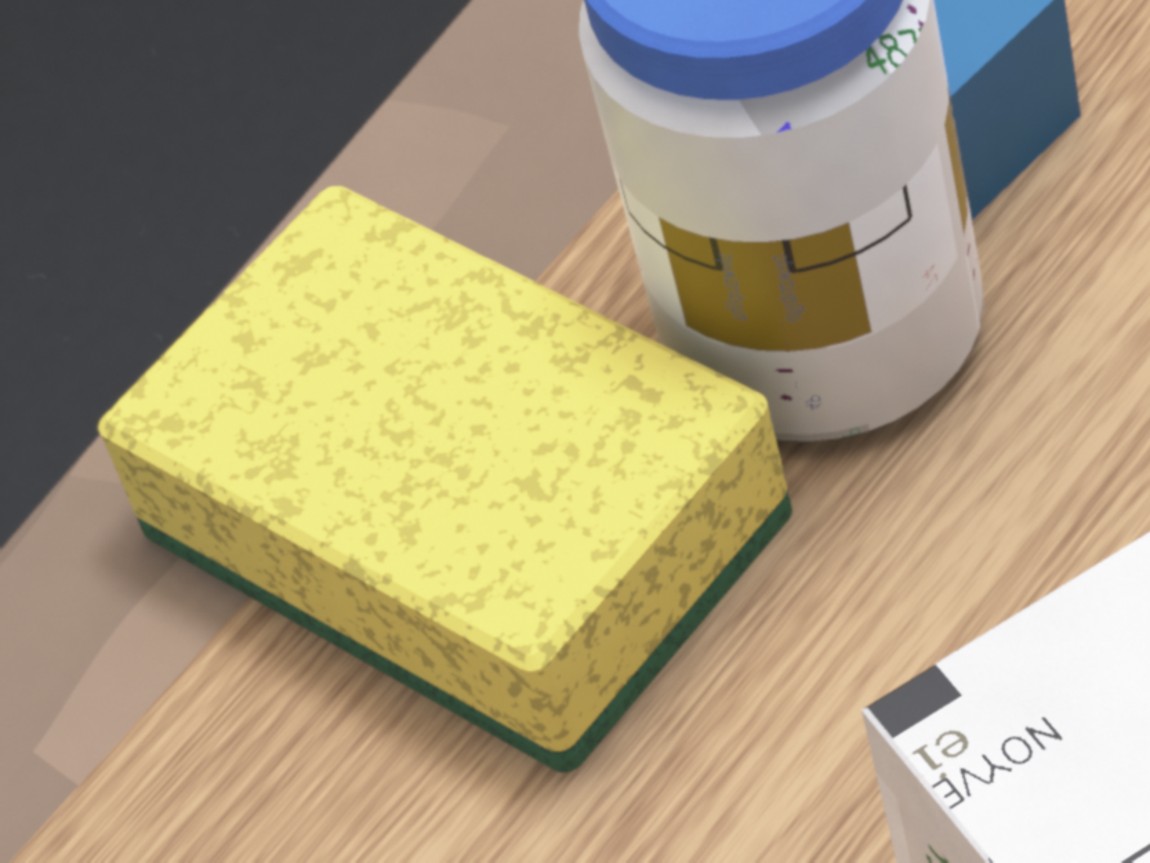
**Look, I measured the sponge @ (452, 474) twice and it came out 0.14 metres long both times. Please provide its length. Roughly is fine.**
0.14 metres

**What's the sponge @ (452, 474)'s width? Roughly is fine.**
0.1 metres

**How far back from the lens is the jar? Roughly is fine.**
0.91 metres

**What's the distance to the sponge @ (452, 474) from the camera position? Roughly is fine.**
0.96 metres

